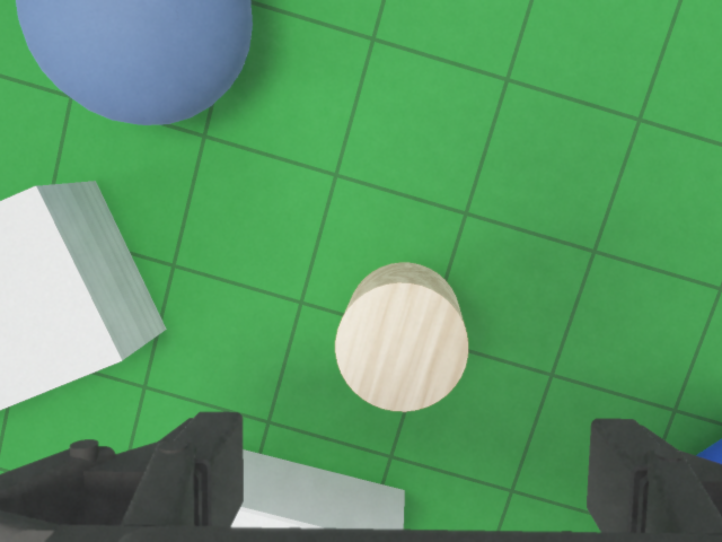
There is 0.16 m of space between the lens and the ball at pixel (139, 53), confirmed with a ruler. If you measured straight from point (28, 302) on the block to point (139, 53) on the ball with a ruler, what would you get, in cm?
about 7.6 cm
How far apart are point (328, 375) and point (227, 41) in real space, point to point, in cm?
about 10.6 cm
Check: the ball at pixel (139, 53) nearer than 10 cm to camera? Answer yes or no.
no
